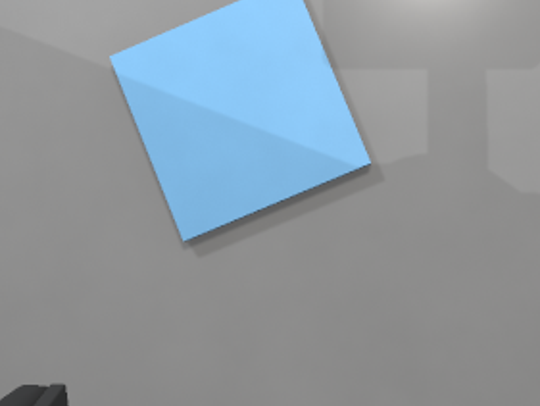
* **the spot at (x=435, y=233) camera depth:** 277mm
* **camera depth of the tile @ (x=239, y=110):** 289mm
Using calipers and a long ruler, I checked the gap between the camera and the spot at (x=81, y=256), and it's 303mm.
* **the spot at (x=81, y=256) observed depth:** 303mm
